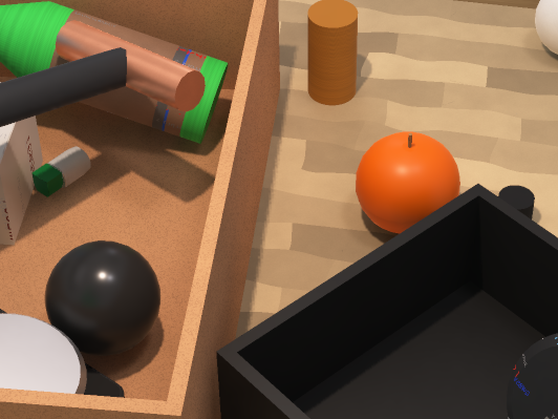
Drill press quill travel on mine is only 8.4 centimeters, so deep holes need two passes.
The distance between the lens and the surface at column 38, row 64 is 95.4 centimeters.
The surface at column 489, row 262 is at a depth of 86.8 centimeters.
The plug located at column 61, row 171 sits 95 centimeters from the camera.
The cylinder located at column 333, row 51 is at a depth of 99.4 centimeters.
